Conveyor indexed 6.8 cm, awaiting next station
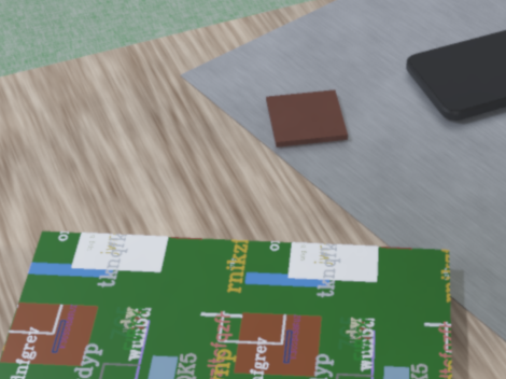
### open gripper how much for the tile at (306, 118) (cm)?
4.6

